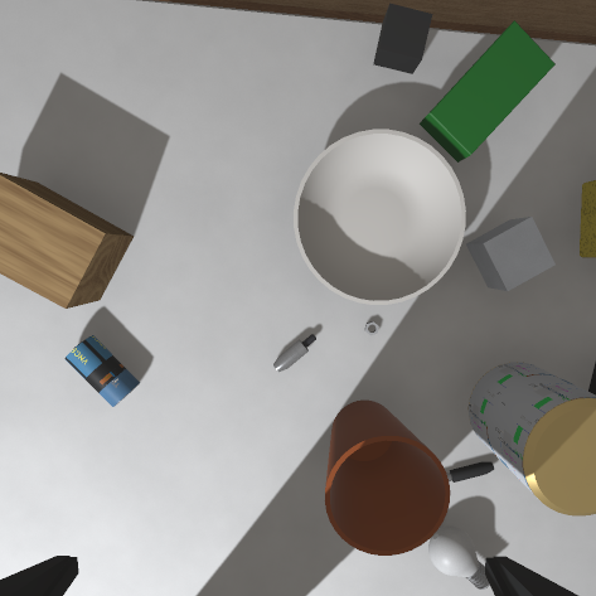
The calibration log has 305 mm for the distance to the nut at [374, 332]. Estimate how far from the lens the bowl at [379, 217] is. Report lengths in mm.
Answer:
300 mm
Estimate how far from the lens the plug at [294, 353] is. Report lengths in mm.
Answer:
301 mm
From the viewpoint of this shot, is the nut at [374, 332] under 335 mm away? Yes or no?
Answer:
yes
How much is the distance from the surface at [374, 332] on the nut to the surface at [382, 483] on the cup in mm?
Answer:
85 mm
